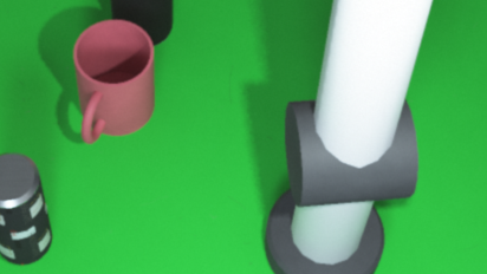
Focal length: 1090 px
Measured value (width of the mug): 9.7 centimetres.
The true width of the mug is 9.7 centimetres.
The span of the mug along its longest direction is 15.6 centimetres.
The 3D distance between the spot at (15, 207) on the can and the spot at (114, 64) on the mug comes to 32.5 centimetres.
